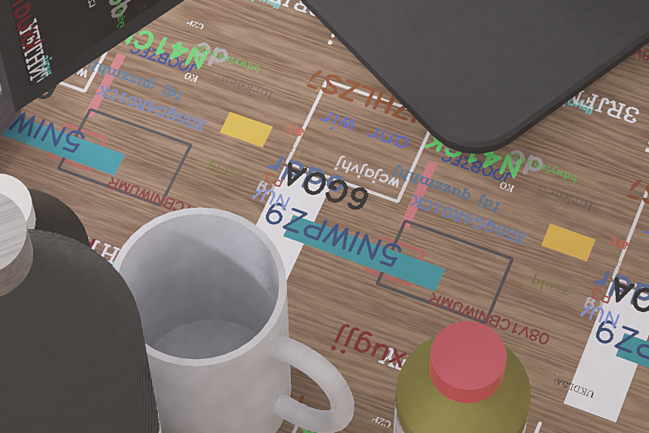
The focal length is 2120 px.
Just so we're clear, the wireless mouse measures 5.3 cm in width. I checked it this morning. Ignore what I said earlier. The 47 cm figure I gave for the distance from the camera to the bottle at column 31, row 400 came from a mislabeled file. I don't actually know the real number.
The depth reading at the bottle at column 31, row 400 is 67.8 cm.
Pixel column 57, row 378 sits 67.9 cm from the camera.
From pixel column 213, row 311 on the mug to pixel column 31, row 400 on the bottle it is 28.8 cm.
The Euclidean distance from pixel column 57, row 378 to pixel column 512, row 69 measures 41.1 cm.
